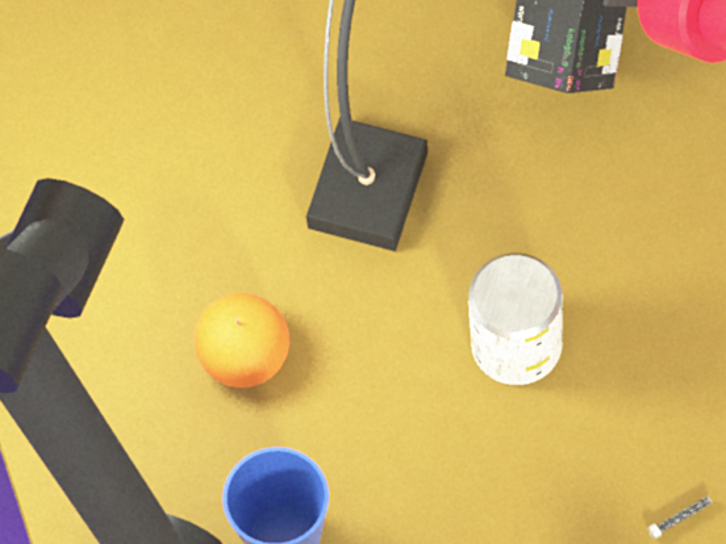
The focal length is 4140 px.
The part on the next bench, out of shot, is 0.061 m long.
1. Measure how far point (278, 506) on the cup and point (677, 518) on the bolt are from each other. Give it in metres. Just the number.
0.32
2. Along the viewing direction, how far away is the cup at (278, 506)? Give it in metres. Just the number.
3.33
